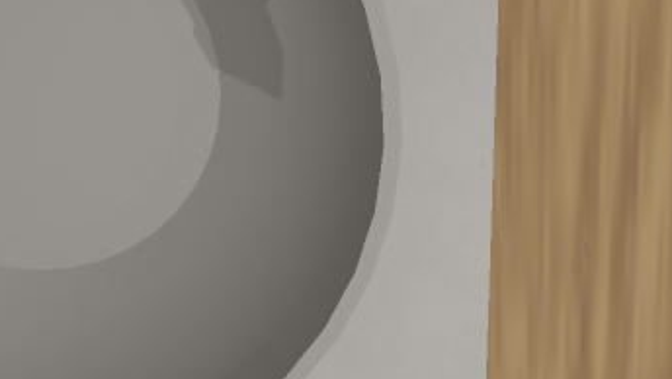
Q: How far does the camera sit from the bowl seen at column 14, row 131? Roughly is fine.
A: 21 cm or so.
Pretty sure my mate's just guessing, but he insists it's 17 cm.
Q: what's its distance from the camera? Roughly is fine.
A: It's 21 cm away.
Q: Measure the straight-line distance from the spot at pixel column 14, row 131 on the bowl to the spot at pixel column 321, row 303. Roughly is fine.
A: That's roughly 7 cm.
